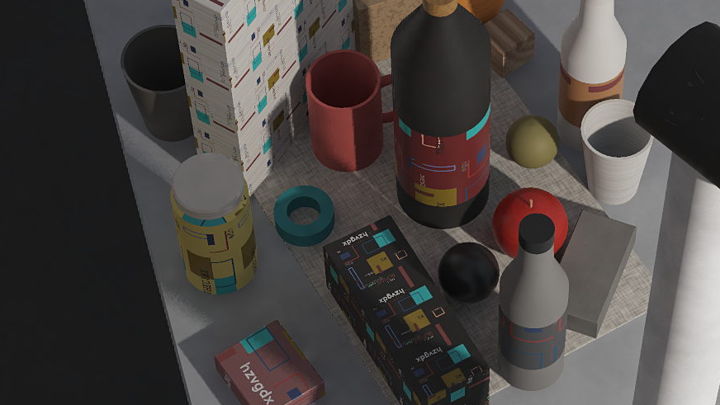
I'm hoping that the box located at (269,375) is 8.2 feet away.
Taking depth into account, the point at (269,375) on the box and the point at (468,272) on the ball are 0.7 feet apart.
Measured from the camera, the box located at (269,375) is 7.2 feet away.
